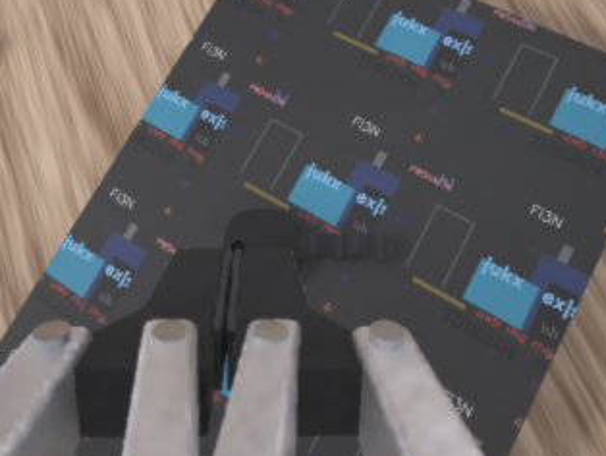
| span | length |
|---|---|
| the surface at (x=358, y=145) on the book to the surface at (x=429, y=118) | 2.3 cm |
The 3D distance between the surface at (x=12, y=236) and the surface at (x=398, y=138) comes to 13.5 cm.
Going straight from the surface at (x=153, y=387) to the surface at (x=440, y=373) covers 11 cm.
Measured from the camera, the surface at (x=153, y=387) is 6.5 cm away.
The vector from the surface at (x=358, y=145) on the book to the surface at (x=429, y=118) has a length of 2.3 cm.
